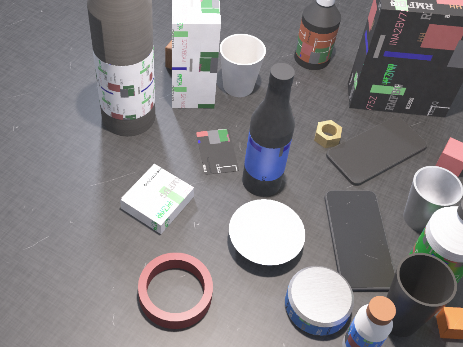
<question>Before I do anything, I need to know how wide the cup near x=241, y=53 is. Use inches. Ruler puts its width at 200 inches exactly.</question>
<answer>That 200 inches doesn't fit this picture. I'd estimate 2.6 inches.</answer>
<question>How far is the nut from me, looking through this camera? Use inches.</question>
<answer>The depth is 39.8 inches.</answer>
